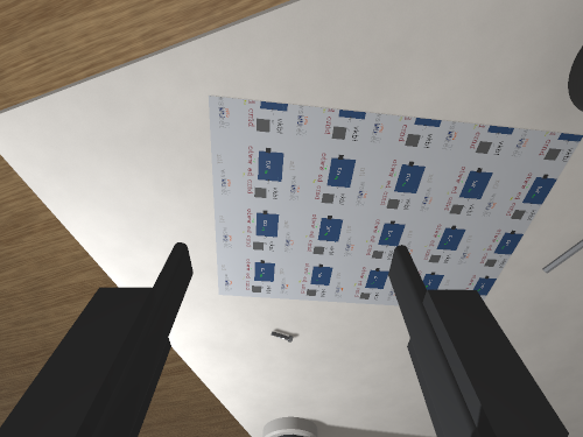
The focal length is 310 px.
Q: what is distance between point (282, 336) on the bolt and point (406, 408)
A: 264 mm
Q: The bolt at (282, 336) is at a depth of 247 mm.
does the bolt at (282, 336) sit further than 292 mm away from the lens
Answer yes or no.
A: no
